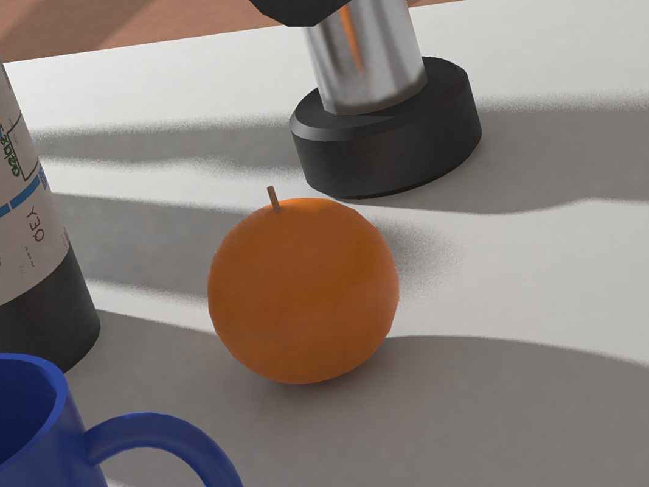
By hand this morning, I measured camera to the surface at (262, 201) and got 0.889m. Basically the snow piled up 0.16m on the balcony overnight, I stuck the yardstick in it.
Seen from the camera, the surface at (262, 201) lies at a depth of 0.889m.
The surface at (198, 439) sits 0.531m from the camera.
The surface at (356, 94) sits 0.847m from the camera.
